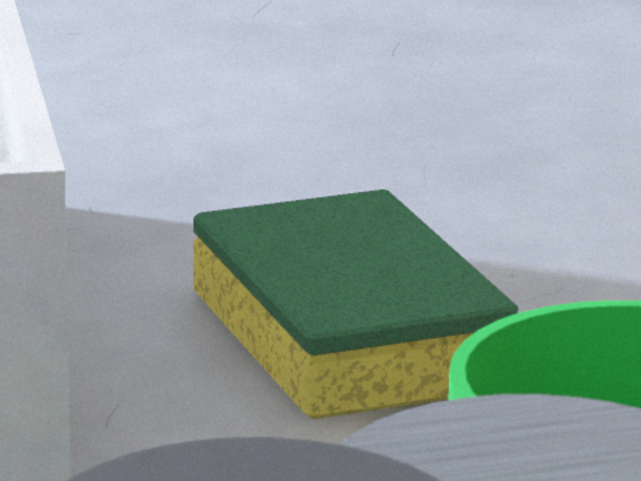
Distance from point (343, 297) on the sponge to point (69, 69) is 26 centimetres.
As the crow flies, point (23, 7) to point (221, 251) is 29 centimetres.
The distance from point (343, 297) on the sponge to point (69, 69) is 26 centimetres.
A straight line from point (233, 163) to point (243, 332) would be 14 centimetres long.
